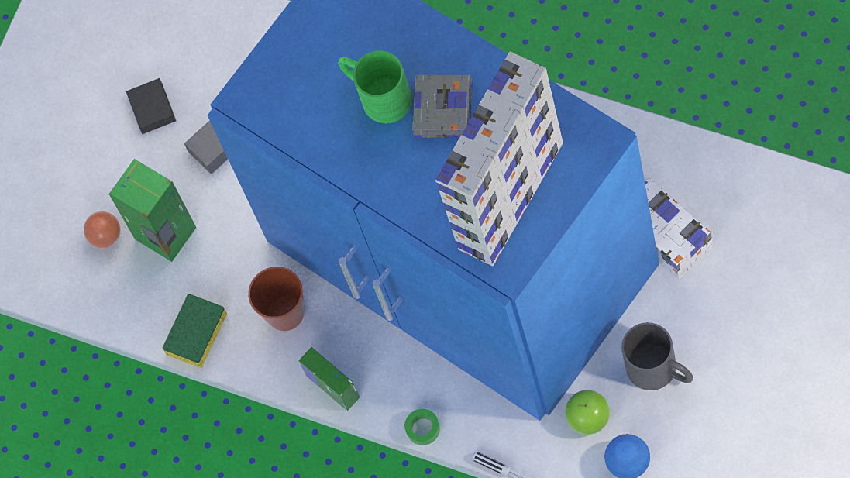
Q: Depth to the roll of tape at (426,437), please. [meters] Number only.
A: 5.02
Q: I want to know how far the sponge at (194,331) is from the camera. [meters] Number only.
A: 5.12
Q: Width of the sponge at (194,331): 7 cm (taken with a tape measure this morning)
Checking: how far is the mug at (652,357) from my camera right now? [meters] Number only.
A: 5.23
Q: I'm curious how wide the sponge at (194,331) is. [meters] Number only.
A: 0.07
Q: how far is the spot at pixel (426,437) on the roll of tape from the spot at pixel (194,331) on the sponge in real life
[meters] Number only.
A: 0.41
